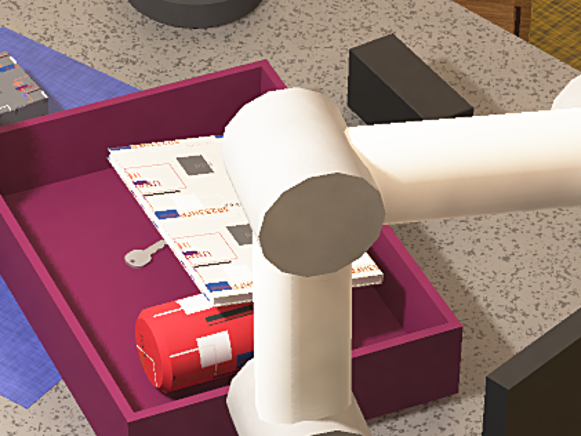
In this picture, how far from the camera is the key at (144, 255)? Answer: Somewhere near 10 feet.
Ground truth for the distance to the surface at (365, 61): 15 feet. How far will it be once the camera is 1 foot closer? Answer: That would be 14 feet.
